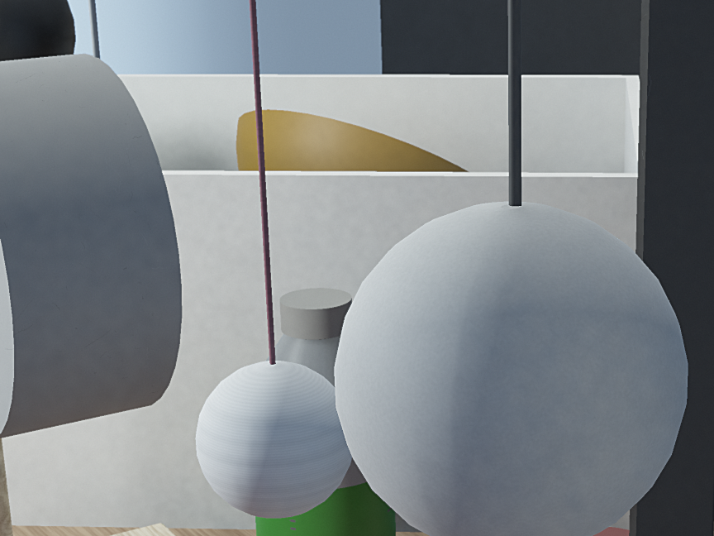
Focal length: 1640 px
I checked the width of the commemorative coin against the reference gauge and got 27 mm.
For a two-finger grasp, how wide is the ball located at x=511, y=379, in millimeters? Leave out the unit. 64
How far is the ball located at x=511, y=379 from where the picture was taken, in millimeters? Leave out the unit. 277
